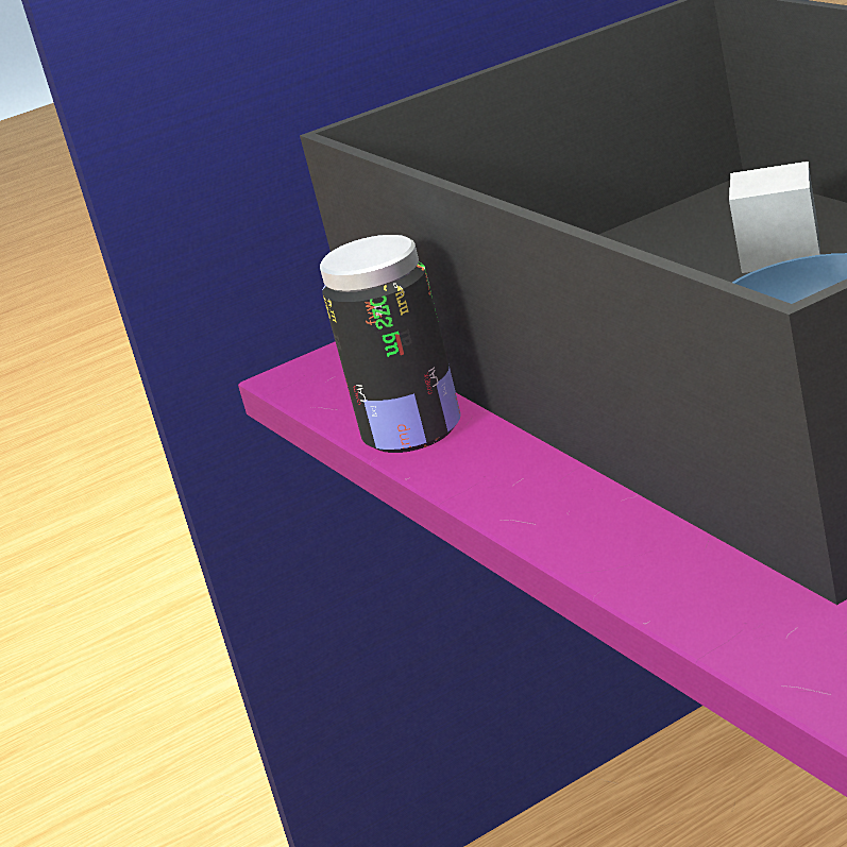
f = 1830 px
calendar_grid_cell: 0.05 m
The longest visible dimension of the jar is 0.15 m.
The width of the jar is 0.07 m.
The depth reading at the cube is 1.39 m.
